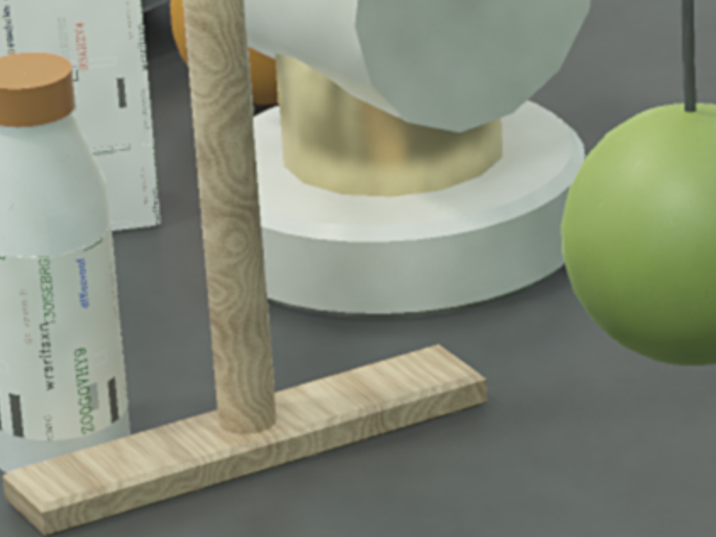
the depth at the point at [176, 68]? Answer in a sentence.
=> Its depth is about 1.692 m.
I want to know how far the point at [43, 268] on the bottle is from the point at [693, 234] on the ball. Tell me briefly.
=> Straight line: 0.343 m.
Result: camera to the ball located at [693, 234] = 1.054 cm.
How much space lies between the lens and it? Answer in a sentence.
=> That 1.054 cm doesn't fit this picture. I'd estimate 1.054 m.
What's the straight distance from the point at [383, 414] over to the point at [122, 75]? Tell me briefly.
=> 0.203 m
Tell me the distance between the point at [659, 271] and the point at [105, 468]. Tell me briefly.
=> Looks like 0.343 m.
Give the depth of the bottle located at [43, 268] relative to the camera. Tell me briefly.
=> 1.345 m or so.
